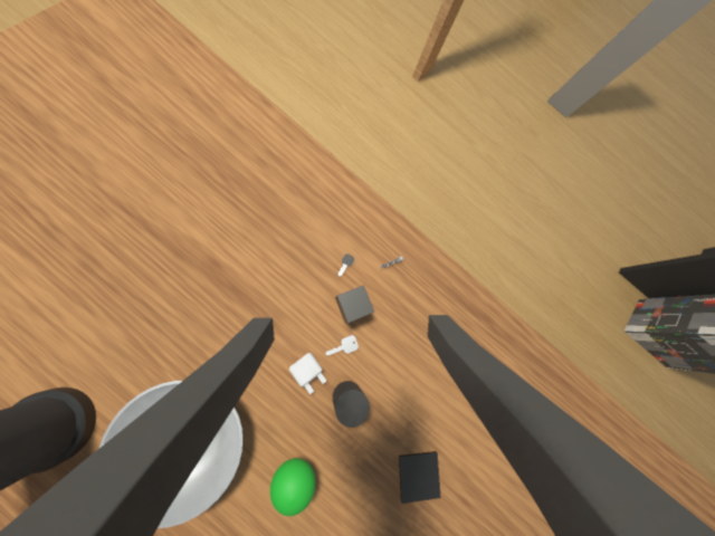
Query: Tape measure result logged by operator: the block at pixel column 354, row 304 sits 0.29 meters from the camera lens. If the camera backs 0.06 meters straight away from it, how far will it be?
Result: That comes to 0.35 meters.
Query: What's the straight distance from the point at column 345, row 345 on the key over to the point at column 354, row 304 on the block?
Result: I get 0.056 meters.
